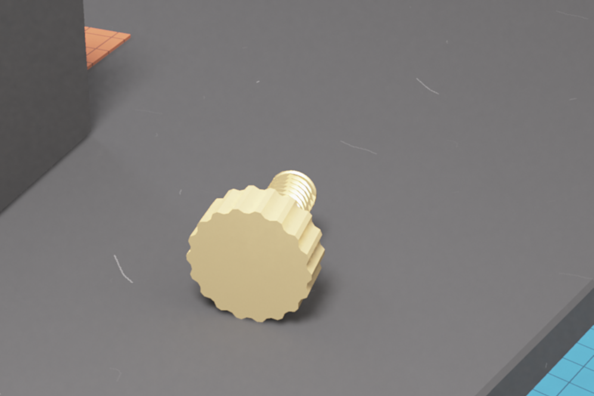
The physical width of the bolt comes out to 50 mm.
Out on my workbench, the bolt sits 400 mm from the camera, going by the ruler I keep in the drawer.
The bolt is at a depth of 400 mm.
